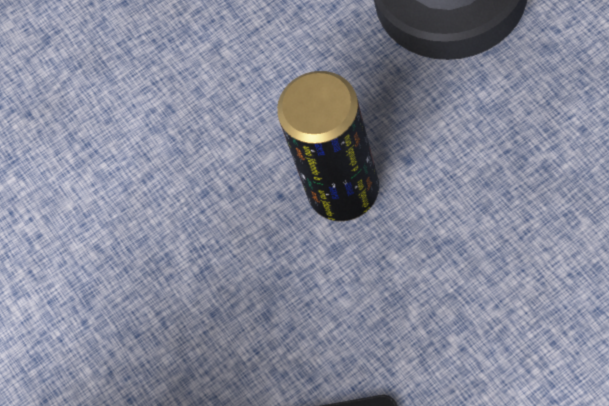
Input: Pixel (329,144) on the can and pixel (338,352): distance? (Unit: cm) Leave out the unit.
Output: 15.9
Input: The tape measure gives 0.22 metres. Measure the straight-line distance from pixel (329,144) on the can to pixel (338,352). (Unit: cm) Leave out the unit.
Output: 22
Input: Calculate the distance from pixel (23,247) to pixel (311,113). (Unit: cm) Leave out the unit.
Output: 37.6
